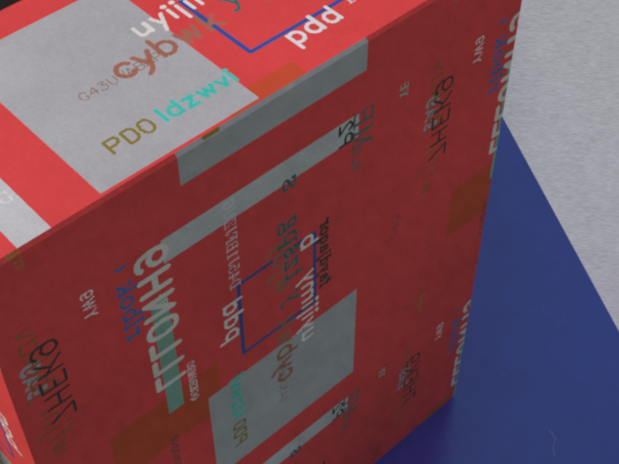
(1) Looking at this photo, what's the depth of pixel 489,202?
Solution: 48.2 centimeters
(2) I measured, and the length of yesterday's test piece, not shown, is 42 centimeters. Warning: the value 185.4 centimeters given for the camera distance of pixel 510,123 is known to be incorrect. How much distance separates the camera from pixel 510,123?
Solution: 187.1 centimeters
